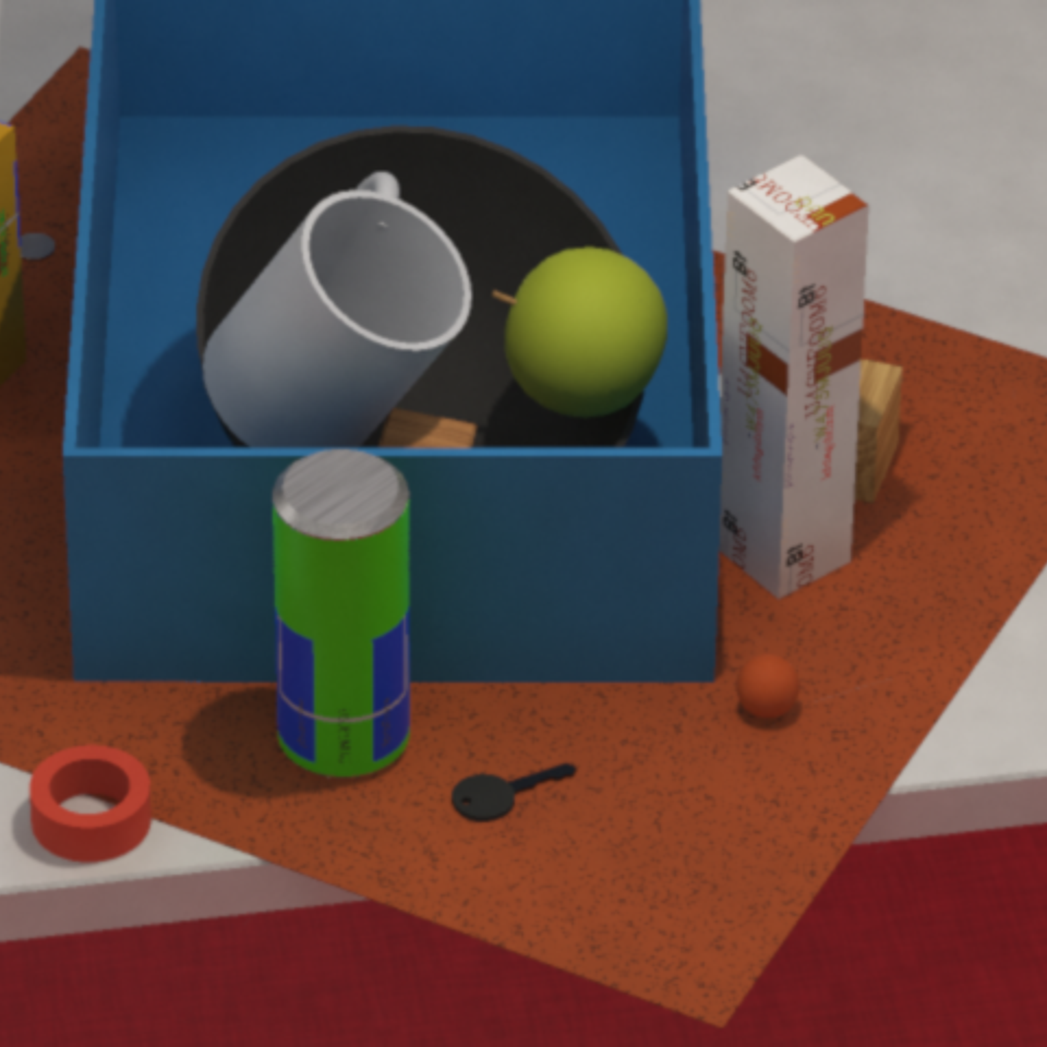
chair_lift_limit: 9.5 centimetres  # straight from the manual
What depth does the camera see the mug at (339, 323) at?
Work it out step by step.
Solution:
Actual span ~ 11.6 cm
Edges: (241, 439), (428, 220)
Span in pixels = sqrt((428 - 241)**2 + (439 - 220)**2) = 288 px
Focal length ~ 6660 px
Depth = focal length * actual span / span in pixels = 6660 * 11.6 / 288 = 268.2 cm
